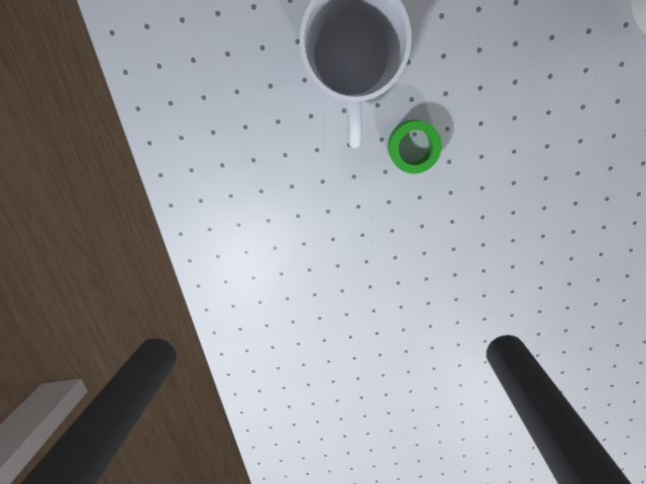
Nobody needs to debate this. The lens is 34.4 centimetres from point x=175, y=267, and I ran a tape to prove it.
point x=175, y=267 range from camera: 34.4 centimetres
